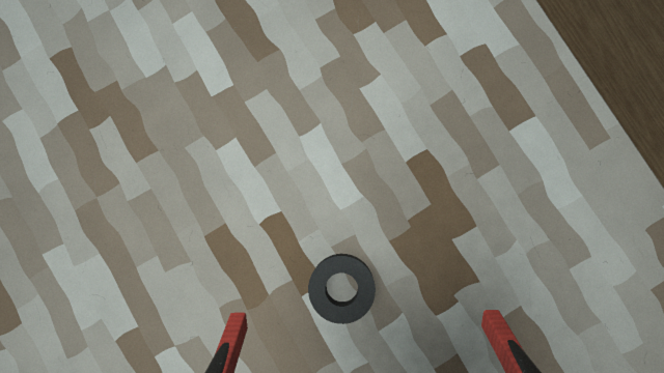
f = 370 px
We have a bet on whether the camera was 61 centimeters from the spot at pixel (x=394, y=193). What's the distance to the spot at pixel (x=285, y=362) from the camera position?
Around 37.8 centimeters.
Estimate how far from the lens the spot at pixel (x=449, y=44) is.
The camera is 38.7 centimeters from the spot at pixel (x=449, y=44).
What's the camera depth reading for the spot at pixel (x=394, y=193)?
I'd say 38.2 centimeters.
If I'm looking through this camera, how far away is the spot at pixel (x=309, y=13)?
39.8 centimeters or so.
